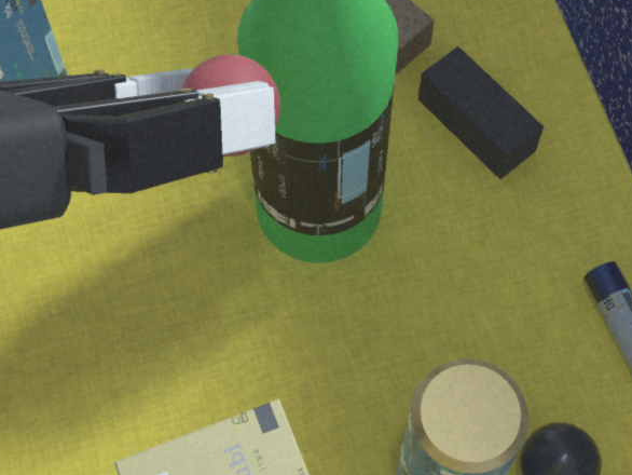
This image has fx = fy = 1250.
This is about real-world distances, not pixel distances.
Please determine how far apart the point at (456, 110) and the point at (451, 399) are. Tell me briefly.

Around 23.6 centimeters, point to point.

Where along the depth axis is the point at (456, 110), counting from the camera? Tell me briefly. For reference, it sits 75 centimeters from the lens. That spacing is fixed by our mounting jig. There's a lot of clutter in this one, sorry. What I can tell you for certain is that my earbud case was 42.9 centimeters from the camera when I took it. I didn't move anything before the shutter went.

Using the given value, 75 centimeters.

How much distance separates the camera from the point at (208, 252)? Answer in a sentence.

It's 74.5 centimeters away.

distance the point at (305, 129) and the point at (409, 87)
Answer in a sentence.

It comes to 21.2 centimeters.

